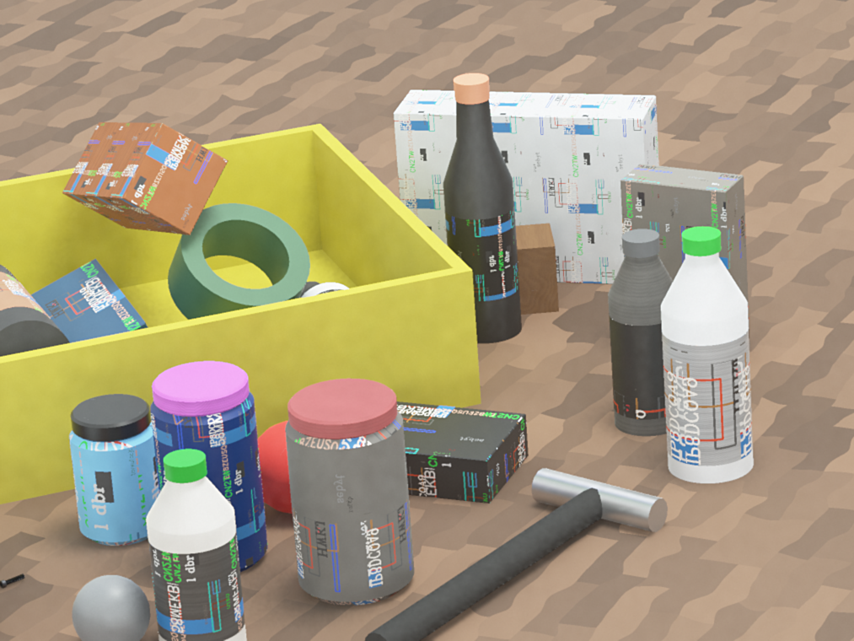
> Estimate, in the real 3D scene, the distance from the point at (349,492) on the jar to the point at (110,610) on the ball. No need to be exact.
about 19 centimetres
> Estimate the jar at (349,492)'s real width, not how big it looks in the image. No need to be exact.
about 9 centimetres
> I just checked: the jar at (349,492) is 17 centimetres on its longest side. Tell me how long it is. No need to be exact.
17 centimetres
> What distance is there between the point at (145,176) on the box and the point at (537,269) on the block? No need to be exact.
about 37 centimetres
